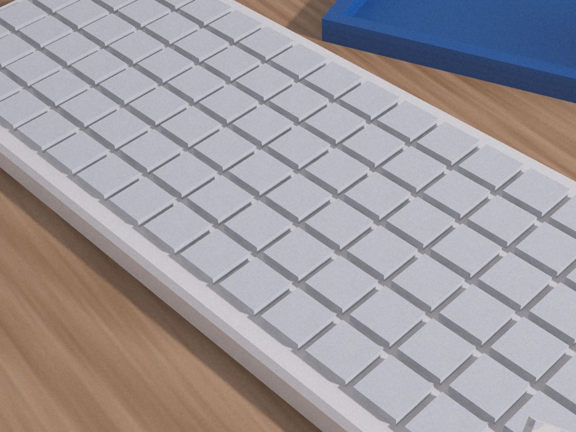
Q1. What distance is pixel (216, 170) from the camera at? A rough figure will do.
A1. 14 inches

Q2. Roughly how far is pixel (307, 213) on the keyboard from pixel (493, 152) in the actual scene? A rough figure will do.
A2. 3 inches

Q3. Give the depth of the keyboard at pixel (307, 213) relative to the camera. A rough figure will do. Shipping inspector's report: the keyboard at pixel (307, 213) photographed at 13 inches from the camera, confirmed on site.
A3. 13 inches

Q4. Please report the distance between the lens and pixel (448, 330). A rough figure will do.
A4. 11 inches

